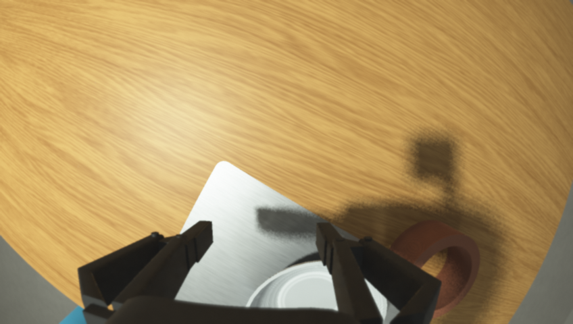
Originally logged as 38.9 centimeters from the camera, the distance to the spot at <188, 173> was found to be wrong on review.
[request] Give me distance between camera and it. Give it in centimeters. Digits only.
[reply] 23.1
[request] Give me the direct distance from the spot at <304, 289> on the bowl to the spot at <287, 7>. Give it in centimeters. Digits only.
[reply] 28.3
